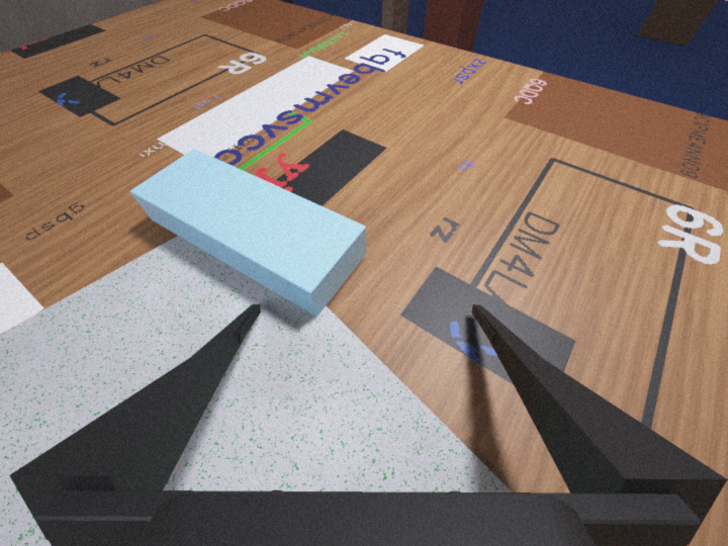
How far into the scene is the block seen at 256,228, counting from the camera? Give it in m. 0.163 m.
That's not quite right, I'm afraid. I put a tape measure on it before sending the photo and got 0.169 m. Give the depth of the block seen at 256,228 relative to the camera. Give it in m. 0.169 m.
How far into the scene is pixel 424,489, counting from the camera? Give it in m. 0.124 m.
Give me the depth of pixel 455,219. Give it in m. 0.208 m.
